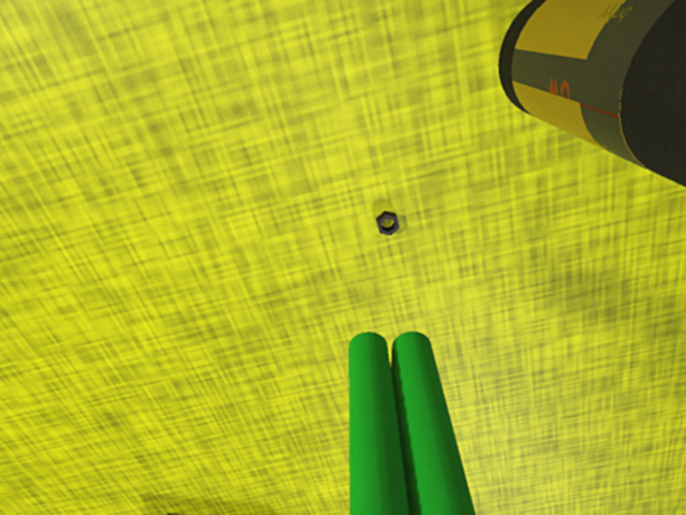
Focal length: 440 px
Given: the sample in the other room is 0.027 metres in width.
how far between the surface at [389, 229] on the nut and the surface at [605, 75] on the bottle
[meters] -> ~0.112 metres
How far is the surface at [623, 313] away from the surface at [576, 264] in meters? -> ~0.045 metres
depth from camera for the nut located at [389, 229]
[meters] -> ~0.206 metres
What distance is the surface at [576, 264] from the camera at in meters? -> ~0.221 metres
